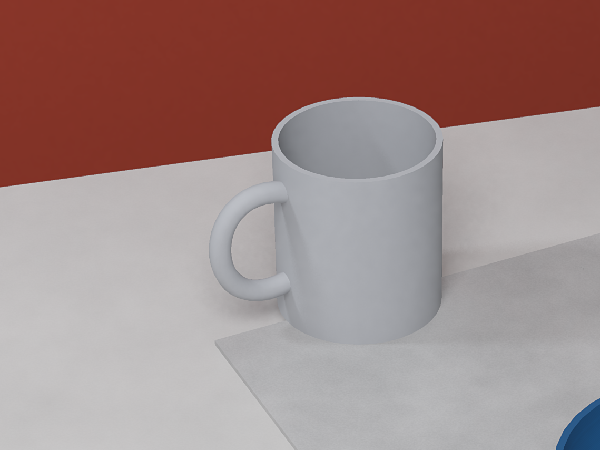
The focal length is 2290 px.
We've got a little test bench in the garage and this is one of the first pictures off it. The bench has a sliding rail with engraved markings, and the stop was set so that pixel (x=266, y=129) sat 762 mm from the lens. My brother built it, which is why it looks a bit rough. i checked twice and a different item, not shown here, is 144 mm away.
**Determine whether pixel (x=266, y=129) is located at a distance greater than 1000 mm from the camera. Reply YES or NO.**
NO.

